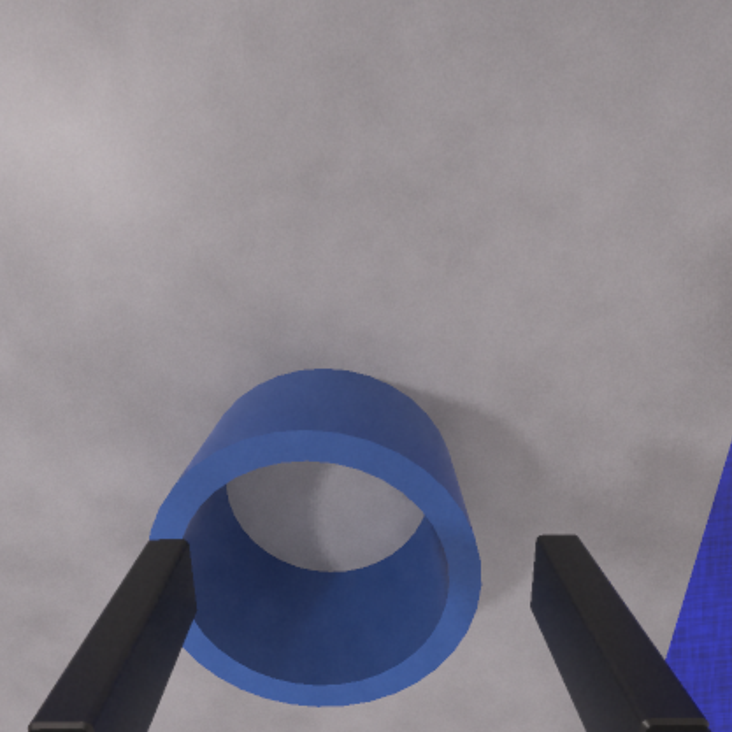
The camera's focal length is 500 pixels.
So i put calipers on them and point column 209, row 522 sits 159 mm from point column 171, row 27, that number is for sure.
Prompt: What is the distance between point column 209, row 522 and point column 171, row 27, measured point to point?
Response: 159 mm

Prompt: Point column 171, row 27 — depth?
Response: around 144 mm

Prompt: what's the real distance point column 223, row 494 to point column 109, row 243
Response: around 100 mm

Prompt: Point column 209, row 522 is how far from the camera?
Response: around 174 mm

